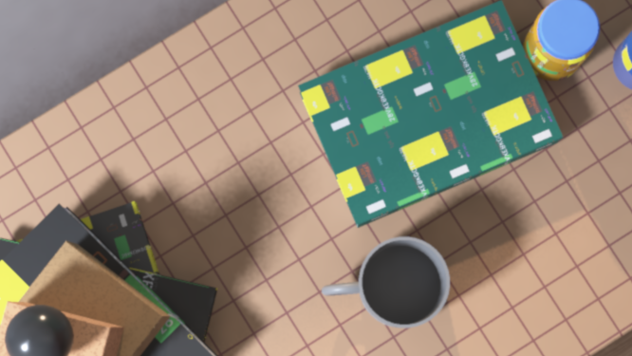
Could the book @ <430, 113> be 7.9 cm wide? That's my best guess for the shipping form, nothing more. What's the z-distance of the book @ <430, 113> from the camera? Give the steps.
Physical span ~ 15.4 cm
Endpoints: (400, 42), (460, 183)
Span in pixels = sqrt((460 - 400)**2 + (183 - 42)**2) = 153 px
Focal length ~ 1110 px
Distance from the camera = focal length * physical span / span in pixels = 1110 * 15.4 / 153 = 111.7 cm
